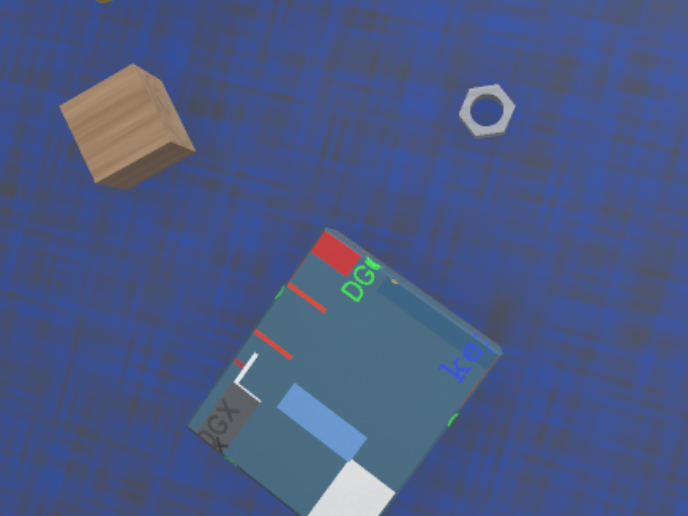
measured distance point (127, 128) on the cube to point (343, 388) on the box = 9 centimetres
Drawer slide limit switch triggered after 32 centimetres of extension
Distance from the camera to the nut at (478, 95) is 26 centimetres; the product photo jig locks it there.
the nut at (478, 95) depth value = 26 centimetres
